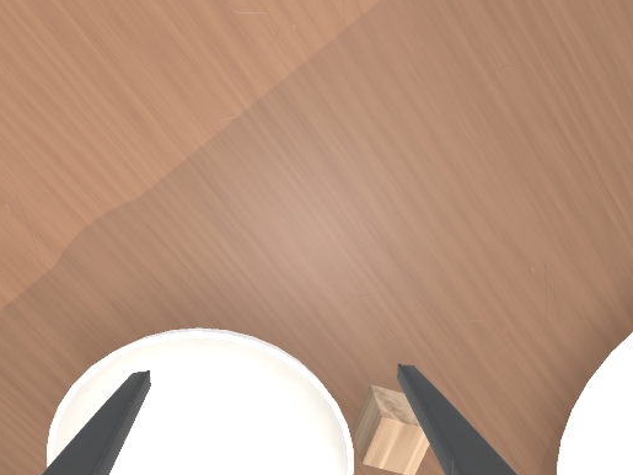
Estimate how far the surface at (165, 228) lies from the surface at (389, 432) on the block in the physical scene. 161 mm
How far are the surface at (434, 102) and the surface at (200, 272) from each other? 150 mm
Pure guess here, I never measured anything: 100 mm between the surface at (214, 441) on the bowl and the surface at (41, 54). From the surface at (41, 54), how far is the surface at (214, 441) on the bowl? 228 mm
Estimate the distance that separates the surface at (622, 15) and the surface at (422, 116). 105 mm
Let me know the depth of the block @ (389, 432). 231 mm
